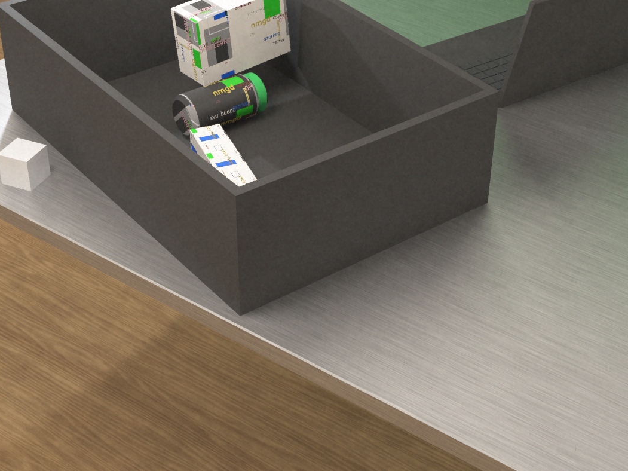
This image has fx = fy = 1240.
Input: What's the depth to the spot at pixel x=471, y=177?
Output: Somewhere near 5.3 ft.
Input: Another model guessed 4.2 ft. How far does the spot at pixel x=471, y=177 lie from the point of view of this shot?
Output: It's 5.3 ft away.
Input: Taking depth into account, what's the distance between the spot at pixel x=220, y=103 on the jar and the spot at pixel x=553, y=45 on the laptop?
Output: roughly 1.6 ft
